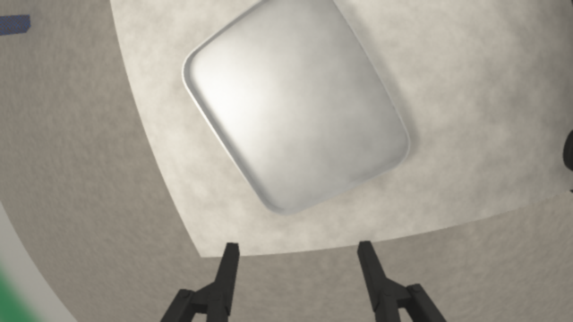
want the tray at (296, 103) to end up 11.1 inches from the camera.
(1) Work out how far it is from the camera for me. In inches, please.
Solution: 15.1
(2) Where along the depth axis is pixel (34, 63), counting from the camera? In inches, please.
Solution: 47.2
